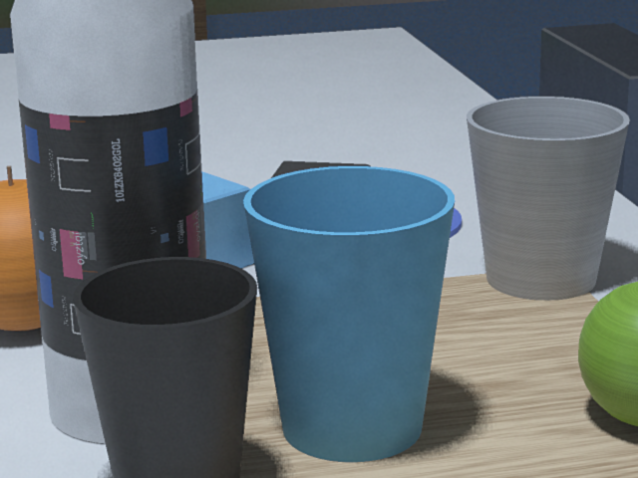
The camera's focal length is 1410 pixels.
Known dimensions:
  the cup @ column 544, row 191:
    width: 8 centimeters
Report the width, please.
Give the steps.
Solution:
True size ≈ 8.0 cm (your figure)
There's nothing to calculate: the width is 8.0 cm.
